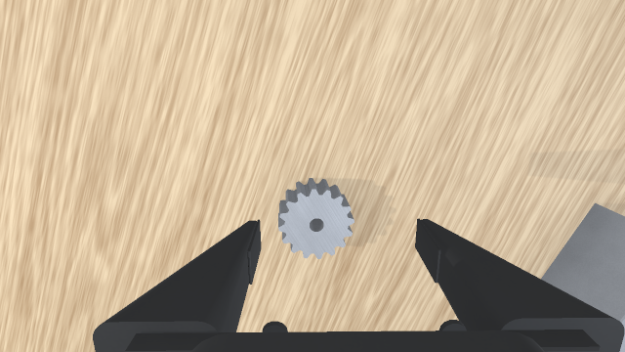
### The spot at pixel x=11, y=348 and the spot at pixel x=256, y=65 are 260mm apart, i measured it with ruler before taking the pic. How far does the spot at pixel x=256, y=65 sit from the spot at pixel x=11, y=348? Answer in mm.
The Euclidean distance from the spot at pixel x=11, y=348 to the spot at pixel x=256, y=65 measures 260mm.

